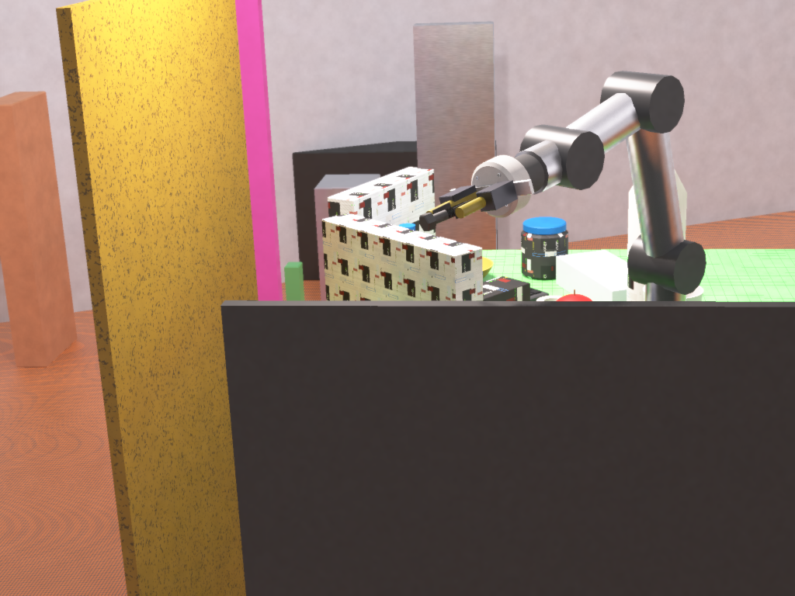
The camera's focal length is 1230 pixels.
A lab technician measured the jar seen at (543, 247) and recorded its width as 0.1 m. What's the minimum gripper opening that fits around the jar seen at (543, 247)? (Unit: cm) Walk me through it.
True span = 10.0 cm (as stated)
No estimate is needed, so the answer is 10.0 cm.
